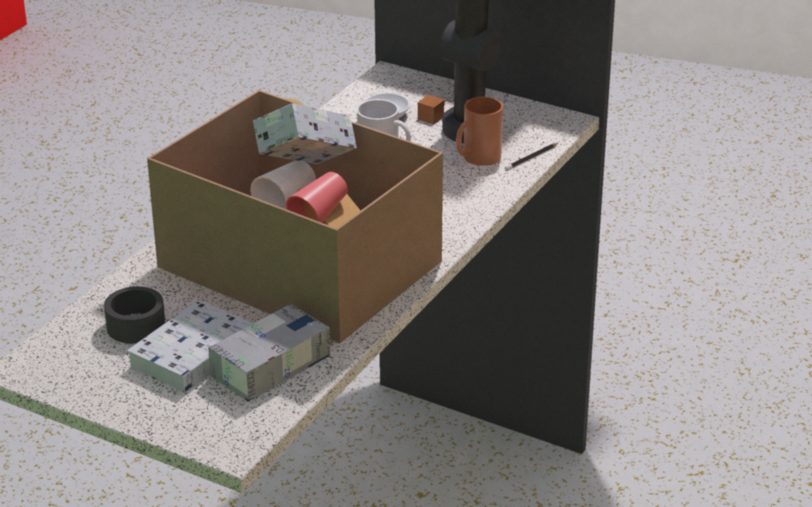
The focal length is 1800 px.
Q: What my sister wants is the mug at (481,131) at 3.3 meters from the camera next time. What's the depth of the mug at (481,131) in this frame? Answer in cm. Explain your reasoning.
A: Physical span ≈ 13.1 cm
Endpoints: (478, 165), (480, 97)
Span in the image = √((480 − 478)² + (165 − 97)²) = 68 px
Depth = focal length × physical span ÷ span in the image = 1800 × 13.1 ÷ 68 = 346.8 cm
